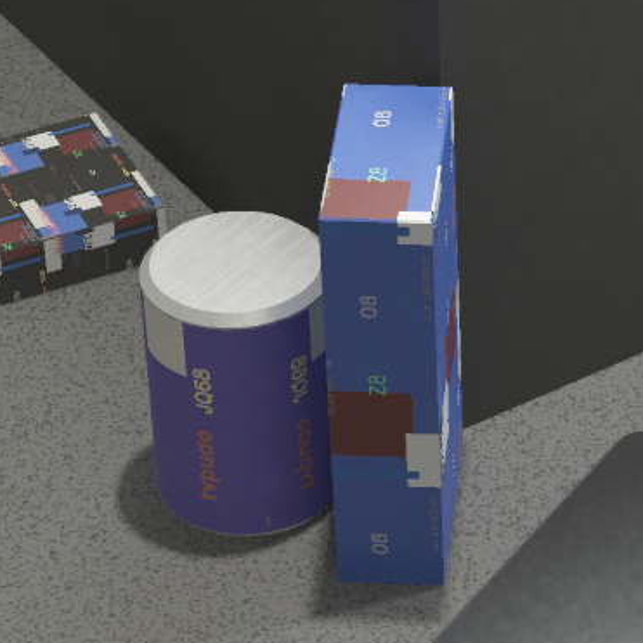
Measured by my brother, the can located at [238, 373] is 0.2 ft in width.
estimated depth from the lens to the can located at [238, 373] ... 4.4 ft
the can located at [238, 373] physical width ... 0.2 ft
